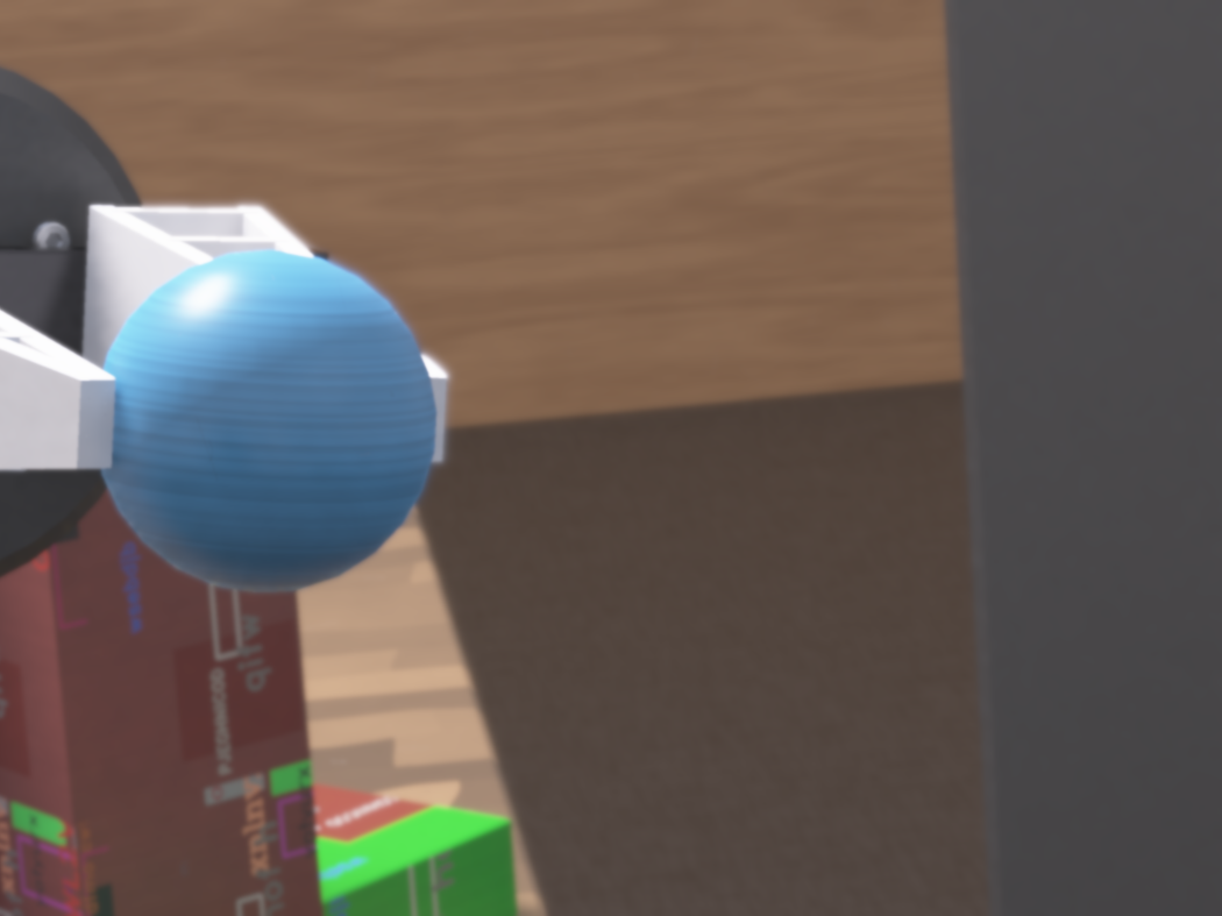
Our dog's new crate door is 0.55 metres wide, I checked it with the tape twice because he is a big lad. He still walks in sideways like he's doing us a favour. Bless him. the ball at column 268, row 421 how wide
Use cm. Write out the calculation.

Depth ≈ 57.7 cm
Opposite edges: (114, 417), (435, 425)
Apparent size = sqrt((435 - 114)^2 + (425 - 417)^2) = 321 px
Focal length ≈ 5040 px
True size = depth * apparent size / focal length = 57.7 * 321 / 5040 = 3.7 cm
